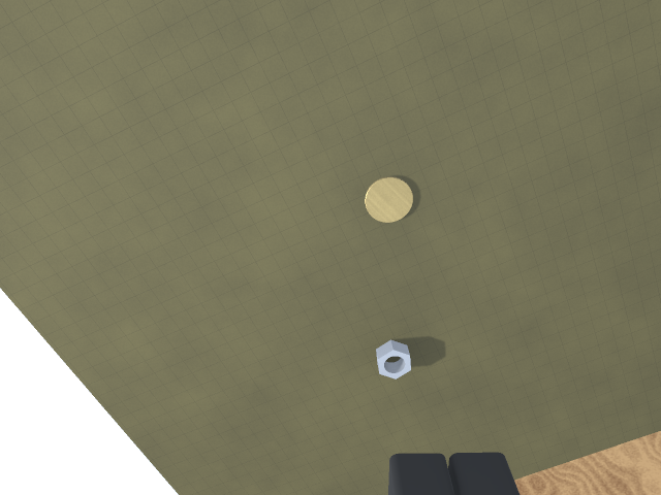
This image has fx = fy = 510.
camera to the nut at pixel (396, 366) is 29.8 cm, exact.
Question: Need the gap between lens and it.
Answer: 29.8 cm

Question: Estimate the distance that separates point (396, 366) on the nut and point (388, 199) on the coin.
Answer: roughly 10.2 cm

